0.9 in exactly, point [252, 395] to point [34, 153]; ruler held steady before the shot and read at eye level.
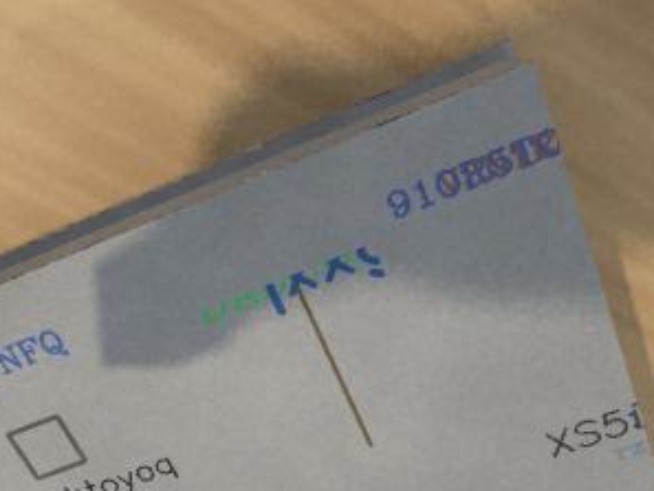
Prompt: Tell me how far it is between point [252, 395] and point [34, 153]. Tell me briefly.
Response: It comes to 0.9 in.

